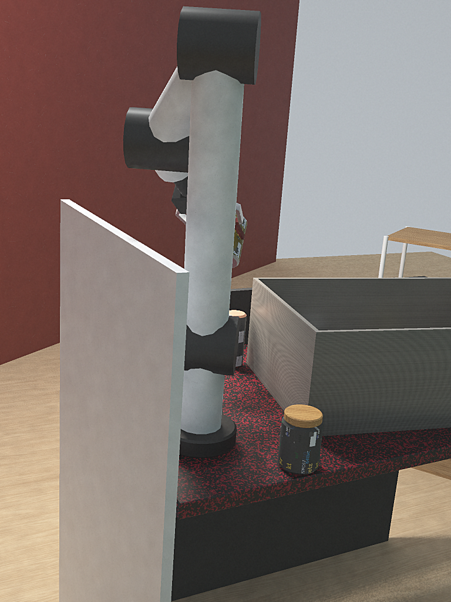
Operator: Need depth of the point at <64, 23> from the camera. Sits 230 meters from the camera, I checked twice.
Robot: 230 meters can't be right. It looks like about 3.68 meters.
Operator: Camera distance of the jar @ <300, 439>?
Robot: 1.23 meters
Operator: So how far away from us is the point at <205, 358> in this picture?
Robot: 1.25 meters
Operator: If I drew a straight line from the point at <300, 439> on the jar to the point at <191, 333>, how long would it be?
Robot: 0.27 meters
